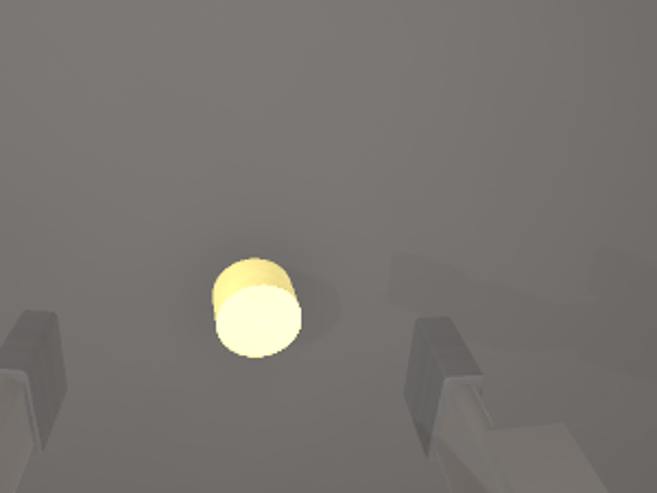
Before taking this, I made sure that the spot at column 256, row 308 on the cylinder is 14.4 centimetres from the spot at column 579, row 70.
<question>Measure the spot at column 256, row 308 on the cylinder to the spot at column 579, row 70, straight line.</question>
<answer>14.4 centimetres</answer>
